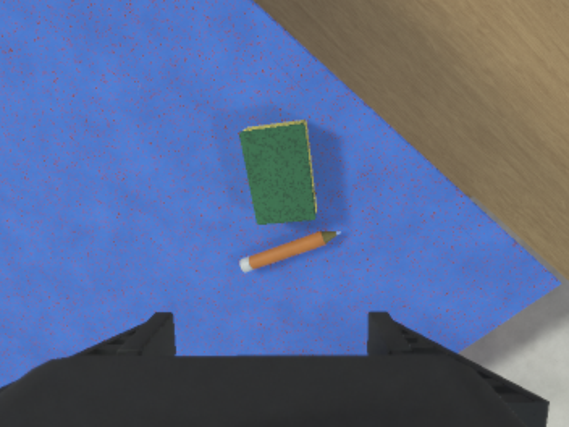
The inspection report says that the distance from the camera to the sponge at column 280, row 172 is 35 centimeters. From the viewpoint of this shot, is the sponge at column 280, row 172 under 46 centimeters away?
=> Yes
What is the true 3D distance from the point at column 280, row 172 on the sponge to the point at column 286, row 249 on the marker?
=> 10 centimeters
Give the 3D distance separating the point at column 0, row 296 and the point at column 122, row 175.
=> 29 centimeters
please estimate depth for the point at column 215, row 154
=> 38 centimeters
